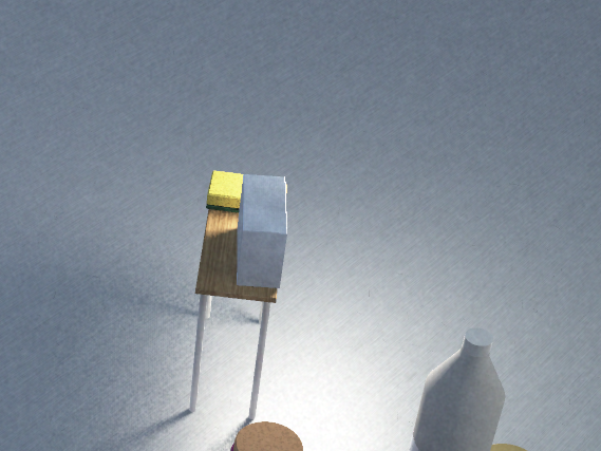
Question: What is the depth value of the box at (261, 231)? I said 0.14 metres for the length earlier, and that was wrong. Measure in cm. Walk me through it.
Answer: Actual size ≈ 14.1 cm
Opposite edges: (259, 287), (265, 175)
Apparent size = √((265 - 259)² + (287 - 175)²) = 112 px
Focal length ≈ 1440 px
Depth = focal length × actual size / apparent size = 1440 × 14.1 / 112 = 181.3 cm
